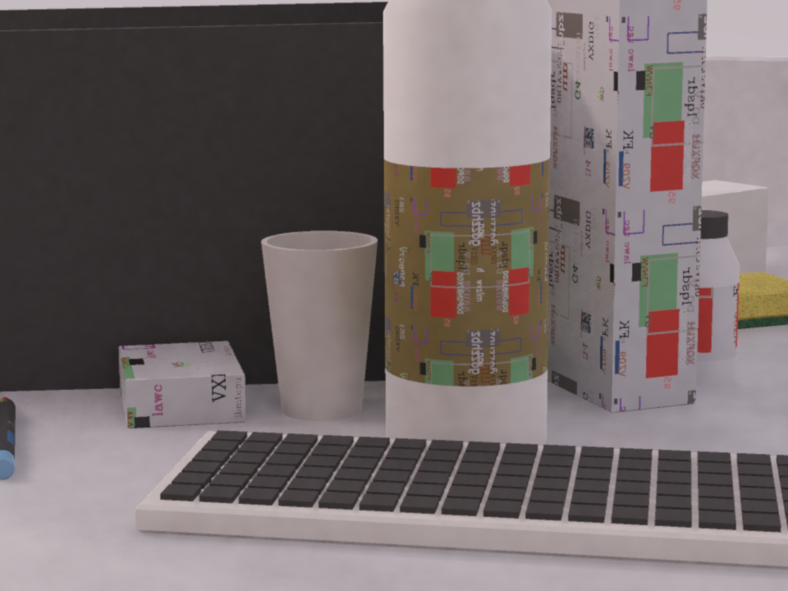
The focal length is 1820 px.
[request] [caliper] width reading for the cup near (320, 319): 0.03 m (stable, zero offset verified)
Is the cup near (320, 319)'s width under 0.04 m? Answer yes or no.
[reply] yes
